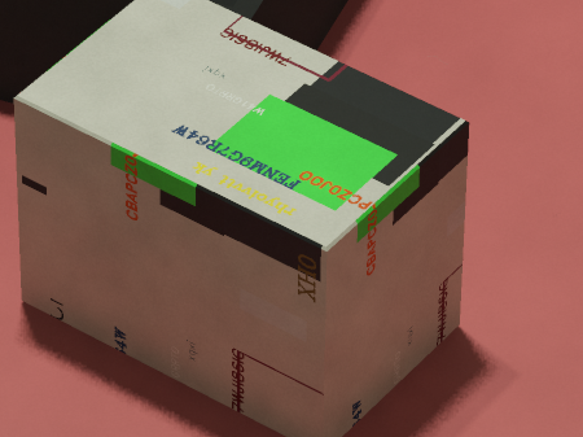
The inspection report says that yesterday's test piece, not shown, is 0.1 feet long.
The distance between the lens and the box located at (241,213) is 4.1 feet.
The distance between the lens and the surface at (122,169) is 4.2 feet.
